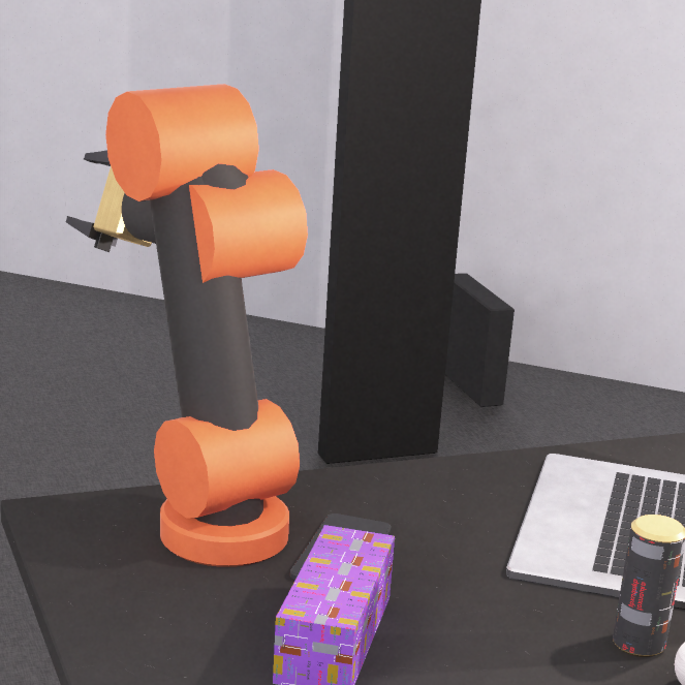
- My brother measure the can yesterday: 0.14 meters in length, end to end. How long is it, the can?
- 0.14 meters
